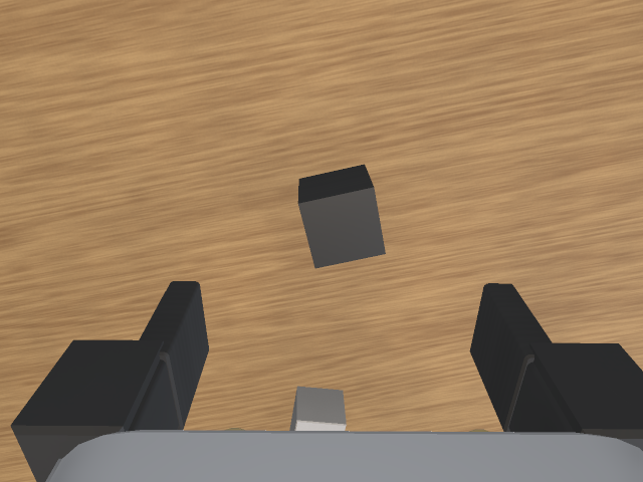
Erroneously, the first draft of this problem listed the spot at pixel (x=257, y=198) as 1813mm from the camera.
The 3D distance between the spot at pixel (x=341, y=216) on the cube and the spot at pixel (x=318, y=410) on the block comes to 112mm.
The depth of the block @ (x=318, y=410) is 224mm.
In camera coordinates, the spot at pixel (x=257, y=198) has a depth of 189mm.
